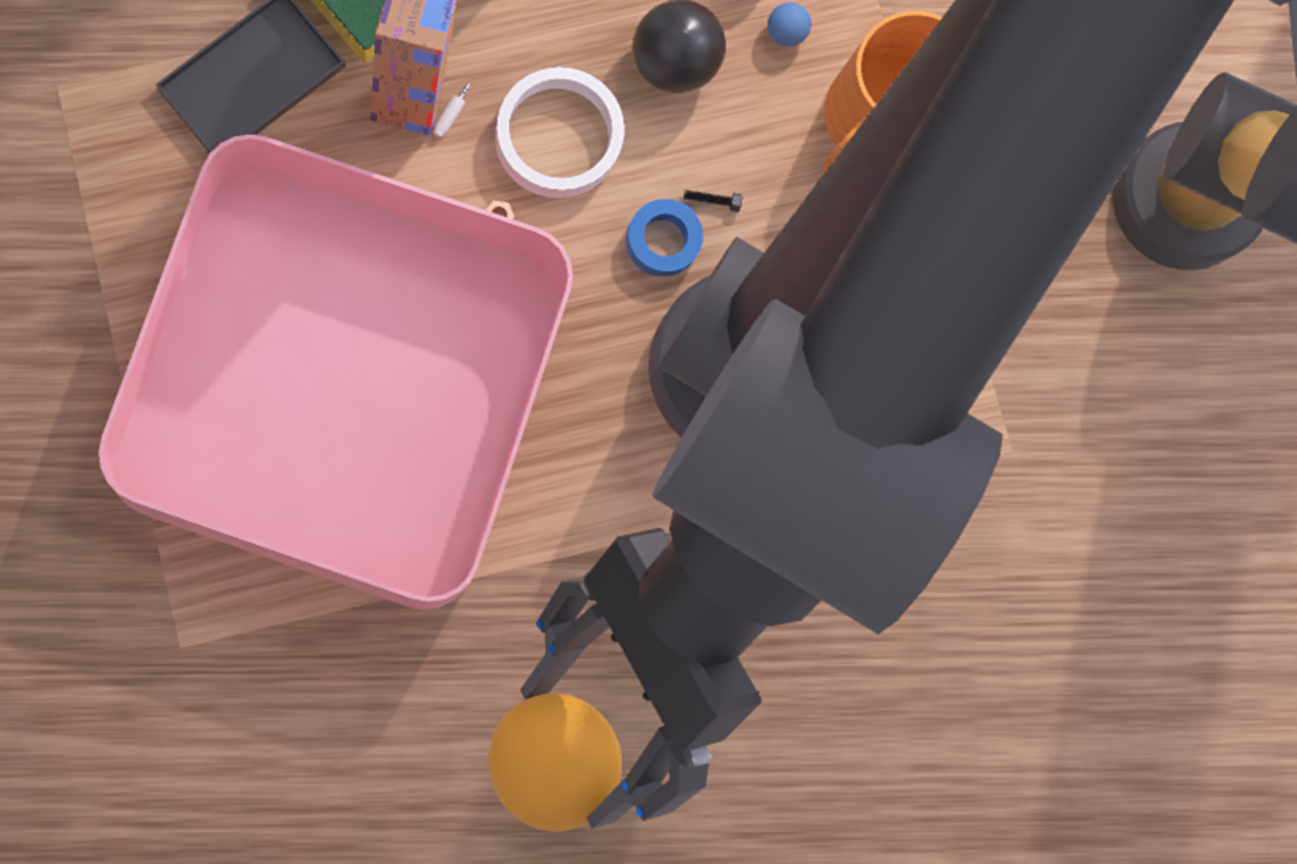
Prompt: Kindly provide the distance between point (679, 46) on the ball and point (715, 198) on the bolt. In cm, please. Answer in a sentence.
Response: Measured in 3D, the distance from point (679, 46) on the ball to point (715, 198) on the bolt is 12 centimetres.

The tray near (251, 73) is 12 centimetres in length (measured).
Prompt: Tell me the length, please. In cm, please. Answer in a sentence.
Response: The overall length of the tray near (251, 73) works out to 12 centimetres.

